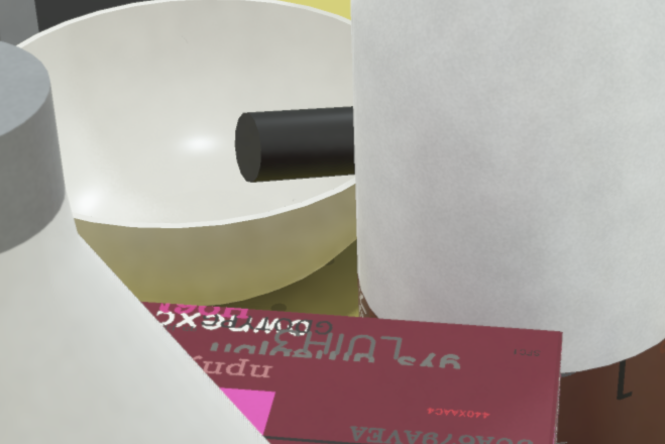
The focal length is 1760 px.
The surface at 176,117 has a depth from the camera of 0.782 m.
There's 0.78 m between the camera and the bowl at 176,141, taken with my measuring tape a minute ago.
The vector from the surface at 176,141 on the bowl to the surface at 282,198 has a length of 0.058 m.
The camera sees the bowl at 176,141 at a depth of 0.78 m.
